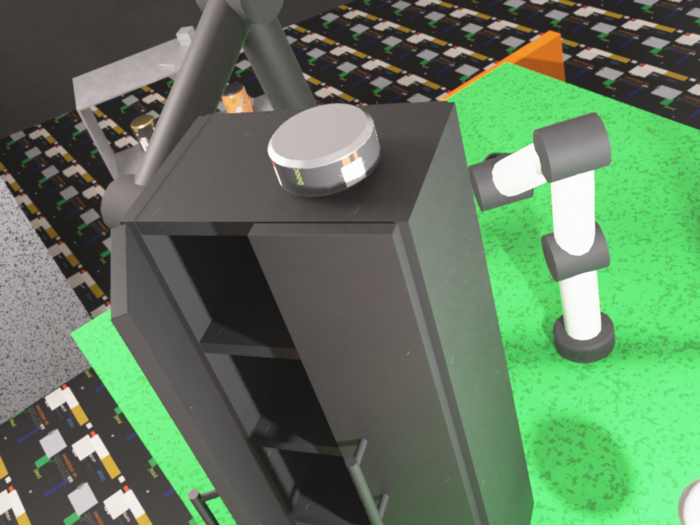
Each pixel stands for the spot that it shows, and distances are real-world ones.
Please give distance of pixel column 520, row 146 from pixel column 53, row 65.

About 123.1 inches, straight-line.

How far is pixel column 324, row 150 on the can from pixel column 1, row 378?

Somewhere around 88.6 inches.

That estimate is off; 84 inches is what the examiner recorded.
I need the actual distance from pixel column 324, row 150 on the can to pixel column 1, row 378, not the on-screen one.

The stated value is 84 inches.

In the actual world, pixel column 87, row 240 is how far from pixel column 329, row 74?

I get 49.9 inches.

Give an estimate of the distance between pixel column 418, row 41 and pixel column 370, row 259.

It comes to 127.9 inches.

